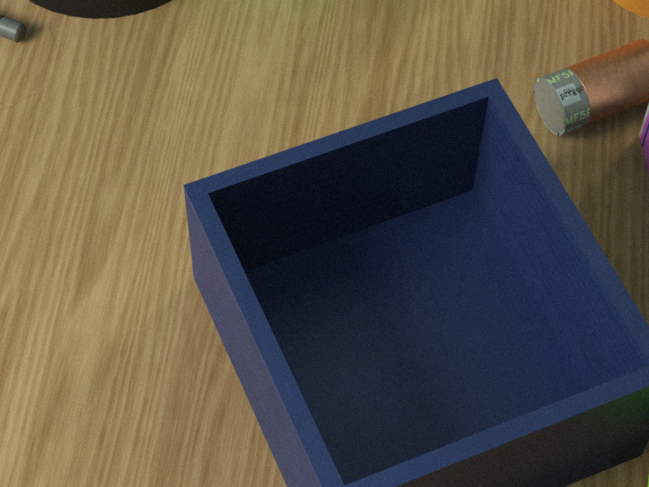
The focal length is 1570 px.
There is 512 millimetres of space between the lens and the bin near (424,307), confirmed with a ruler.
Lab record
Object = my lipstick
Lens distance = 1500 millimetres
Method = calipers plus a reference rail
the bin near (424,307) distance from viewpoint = 512 millimetres
